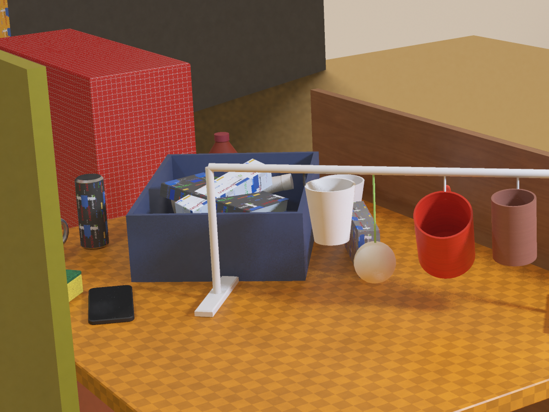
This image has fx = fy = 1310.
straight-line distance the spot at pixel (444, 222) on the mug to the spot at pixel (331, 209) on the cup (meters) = 0.19
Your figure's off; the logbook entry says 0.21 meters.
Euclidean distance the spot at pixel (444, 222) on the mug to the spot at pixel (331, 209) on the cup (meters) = 0.21
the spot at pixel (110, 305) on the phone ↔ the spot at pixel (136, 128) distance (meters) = 1.57
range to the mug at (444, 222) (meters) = 2.32
